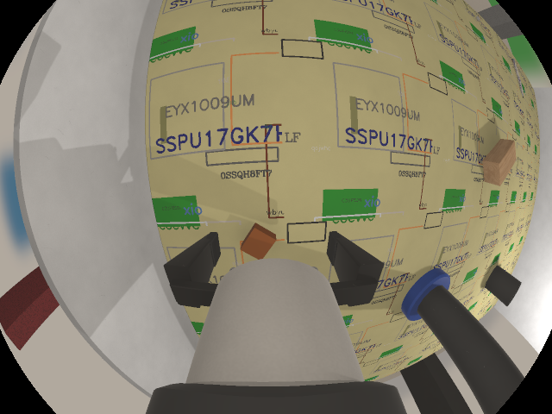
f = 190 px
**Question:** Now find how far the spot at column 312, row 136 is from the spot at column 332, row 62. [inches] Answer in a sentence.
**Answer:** The 3D distance between the spot at column 332, row 62 and the spot at column 312, row 136 comes to 2.8 inches.

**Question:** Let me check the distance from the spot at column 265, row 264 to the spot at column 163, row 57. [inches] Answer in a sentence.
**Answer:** The Euclidean distance from the spot at column 265, row 264 to the spot at column 163, row 57 measures 7.5 inches.

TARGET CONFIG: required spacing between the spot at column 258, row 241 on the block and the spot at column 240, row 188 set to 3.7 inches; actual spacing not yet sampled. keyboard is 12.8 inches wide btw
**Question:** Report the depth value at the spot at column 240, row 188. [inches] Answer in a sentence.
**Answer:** The camera sees the spot at column 240, row 188 at a depth of 5.8 inches.

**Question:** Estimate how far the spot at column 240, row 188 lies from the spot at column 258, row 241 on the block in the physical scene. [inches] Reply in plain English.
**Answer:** Straight-line distance, the spot at column 258, row 241 on the block to the spot at column 240, row 188: 1.8 inches.

